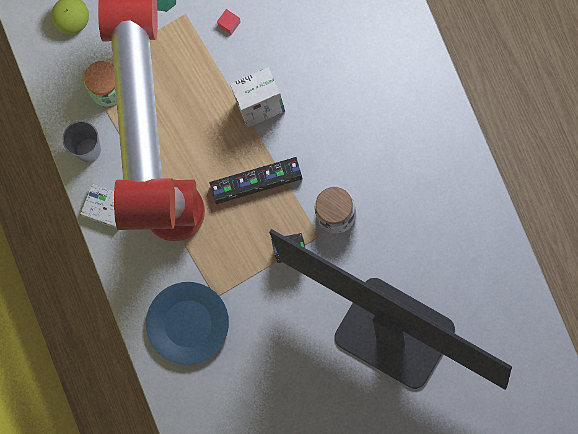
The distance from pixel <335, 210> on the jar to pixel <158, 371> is 0.52 metres.
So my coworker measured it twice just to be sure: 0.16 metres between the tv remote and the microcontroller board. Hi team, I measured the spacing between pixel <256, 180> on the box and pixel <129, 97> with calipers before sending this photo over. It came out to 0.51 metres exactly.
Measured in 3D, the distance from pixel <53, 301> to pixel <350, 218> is 1.17 metres.
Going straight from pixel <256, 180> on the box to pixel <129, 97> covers 0.51 metres.
